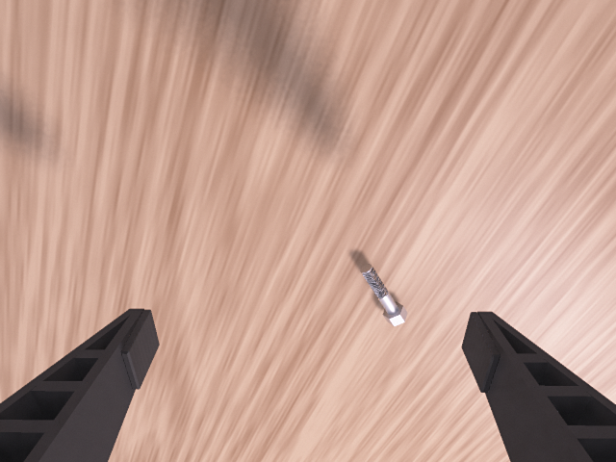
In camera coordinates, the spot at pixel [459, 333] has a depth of 20.6 centimeters.
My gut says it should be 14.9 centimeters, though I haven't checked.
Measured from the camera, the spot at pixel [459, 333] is 20.6 centimeters away.
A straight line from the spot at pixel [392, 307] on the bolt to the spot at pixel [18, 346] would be 19.3 centimeters long.
